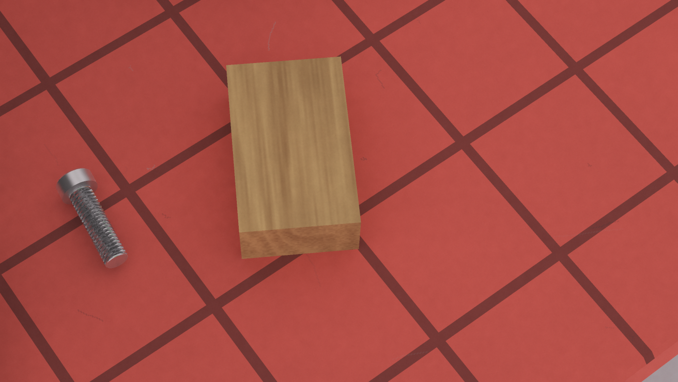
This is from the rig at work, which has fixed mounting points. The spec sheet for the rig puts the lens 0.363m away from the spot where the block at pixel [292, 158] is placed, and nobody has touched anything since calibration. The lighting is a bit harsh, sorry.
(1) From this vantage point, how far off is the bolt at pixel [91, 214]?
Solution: about 0.364m
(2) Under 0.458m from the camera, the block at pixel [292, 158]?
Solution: yes
